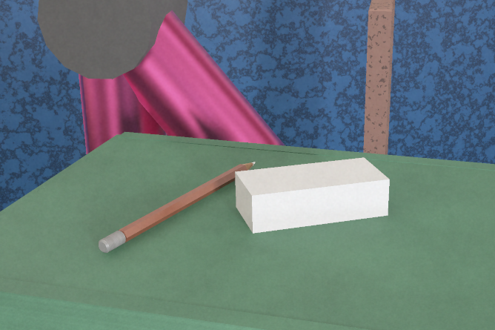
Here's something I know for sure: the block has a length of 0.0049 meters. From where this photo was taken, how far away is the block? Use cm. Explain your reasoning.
0.0049 meters can't be right, so I'll go by the picture.
Physical span ≈ 8.5 cm
Endpoints: (236, 203), (388, 186)
Span in pixels = √((388 − 236)² + (203 − 186)²) = 153 px
Focal length ≈ 810 px
Distance = focal length × physical span ÷ span in pixels = 810 × 8.5 ÷ 153 = 45.0 cm
